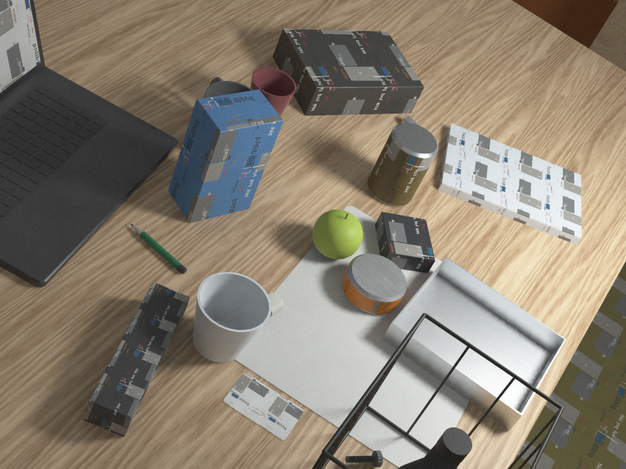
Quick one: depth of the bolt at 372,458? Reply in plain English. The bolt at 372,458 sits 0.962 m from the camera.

0.962 m.

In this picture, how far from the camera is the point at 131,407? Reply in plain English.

0.891 m from the camera.

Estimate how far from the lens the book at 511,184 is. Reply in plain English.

The depth is 1.337 m.

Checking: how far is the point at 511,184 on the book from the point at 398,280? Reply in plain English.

It comes to 0.305 m.

